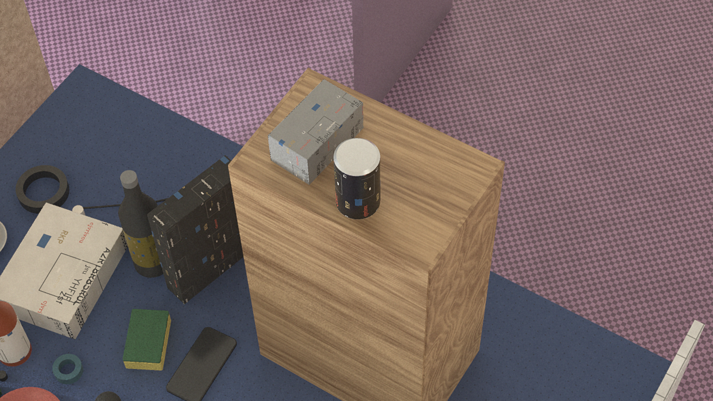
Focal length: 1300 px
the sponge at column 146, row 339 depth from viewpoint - 2.48 m
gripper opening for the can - 0.06 m
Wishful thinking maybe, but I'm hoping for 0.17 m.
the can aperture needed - 0.06 m
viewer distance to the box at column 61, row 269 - 2.54 m
